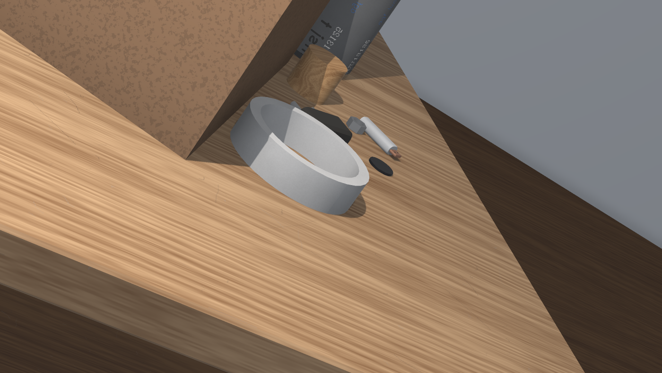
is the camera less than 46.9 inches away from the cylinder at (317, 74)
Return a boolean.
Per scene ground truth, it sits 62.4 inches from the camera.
False
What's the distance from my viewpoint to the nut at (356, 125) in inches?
62.8 inches.
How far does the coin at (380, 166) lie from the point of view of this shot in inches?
60.9 inches.
